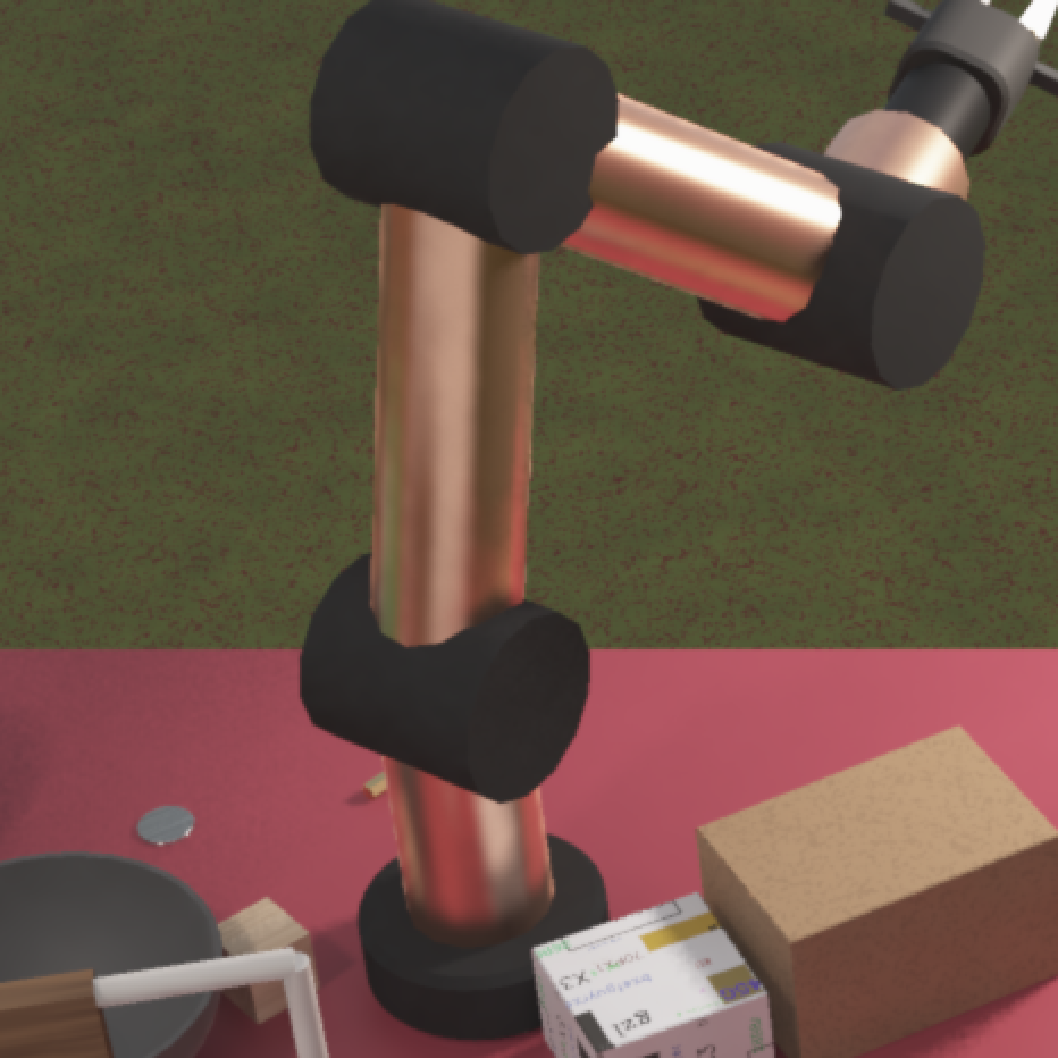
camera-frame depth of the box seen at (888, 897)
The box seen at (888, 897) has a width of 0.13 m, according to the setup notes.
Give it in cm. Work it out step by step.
Real span = 13.0 cm (given)
Edge pixels: (742, 956), (1053, 829)
Span in the image = sqrt((1053 - 742)^2 + (956 - 829)^2) = 336 px
Focal length ≈ 4690 px
Distance = focal length * real span / span in the image = 4690 * 13.0 / 336 = 181.5 cm
